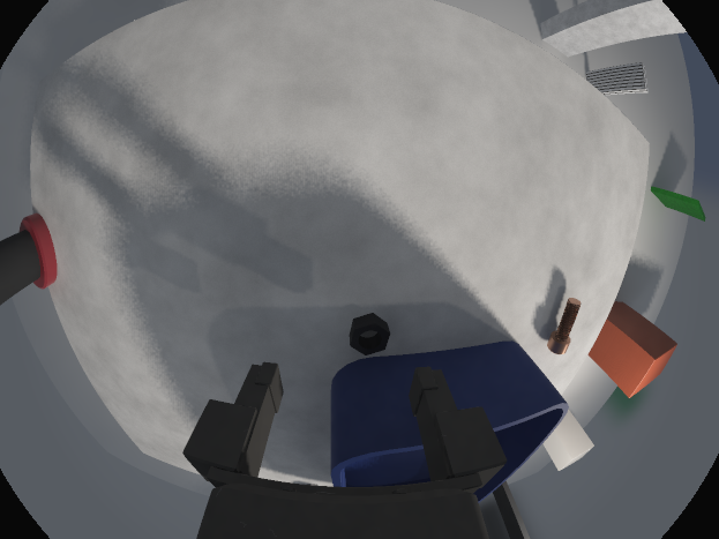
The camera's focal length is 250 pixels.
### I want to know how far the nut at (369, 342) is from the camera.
182 mm

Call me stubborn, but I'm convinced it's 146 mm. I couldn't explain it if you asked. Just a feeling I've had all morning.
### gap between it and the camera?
182 mm

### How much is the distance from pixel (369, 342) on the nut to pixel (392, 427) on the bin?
66 mm

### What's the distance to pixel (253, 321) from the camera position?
175 mm

